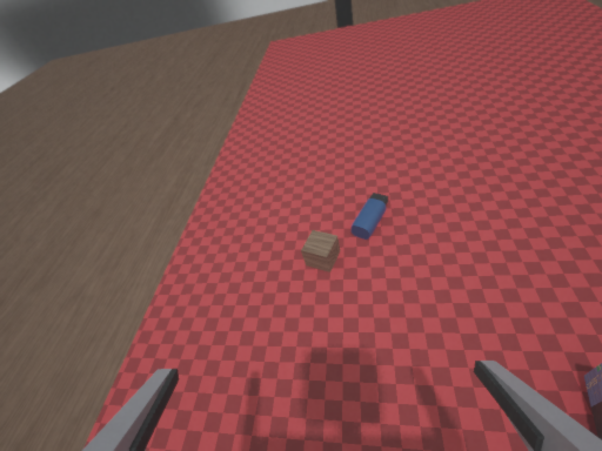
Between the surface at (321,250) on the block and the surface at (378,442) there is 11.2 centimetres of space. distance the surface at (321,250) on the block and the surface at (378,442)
11.2 centimetres.
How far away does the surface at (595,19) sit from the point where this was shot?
Approximately 41.3 centimetres.
